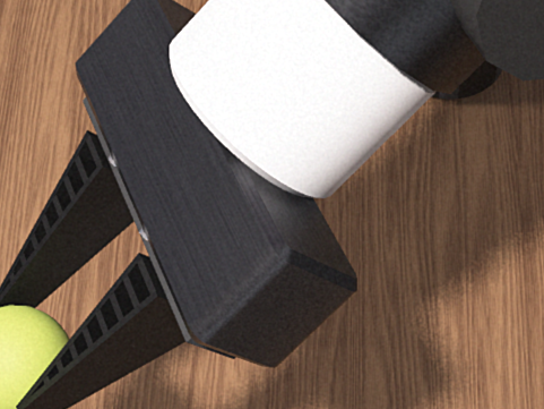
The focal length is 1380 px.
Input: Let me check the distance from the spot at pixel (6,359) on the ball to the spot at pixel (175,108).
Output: 10 centimeters
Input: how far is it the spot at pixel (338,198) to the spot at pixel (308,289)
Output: 39 centimeters
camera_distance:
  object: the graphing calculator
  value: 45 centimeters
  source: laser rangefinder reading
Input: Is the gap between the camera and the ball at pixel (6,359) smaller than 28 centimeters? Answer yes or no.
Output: no
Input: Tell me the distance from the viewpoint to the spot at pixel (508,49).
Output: 37 centimeters
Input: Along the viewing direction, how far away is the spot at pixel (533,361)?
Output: 71 centimeters
